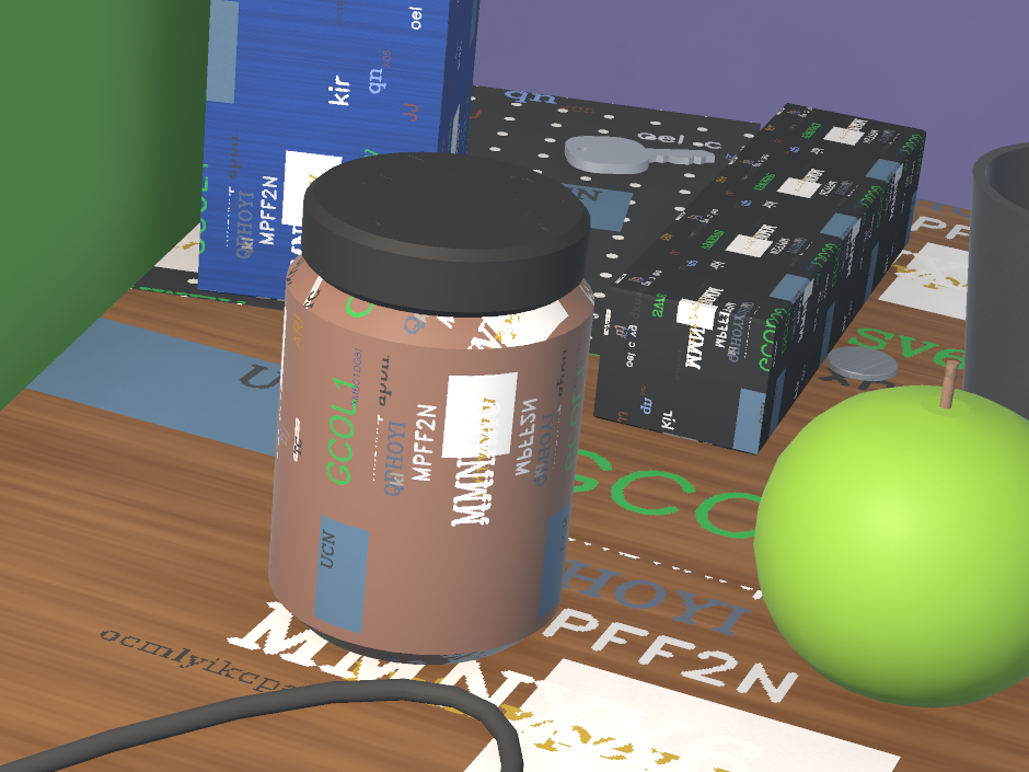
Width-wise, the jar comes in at 6 centimetres.
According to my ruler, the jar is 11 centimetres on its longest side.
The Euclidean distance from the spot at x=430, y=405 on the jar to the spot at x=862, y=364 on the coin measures 23 centimetres.
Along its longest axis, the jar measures 11 centimetres.
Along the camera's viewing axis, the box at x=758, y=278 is 72 centimetres out.
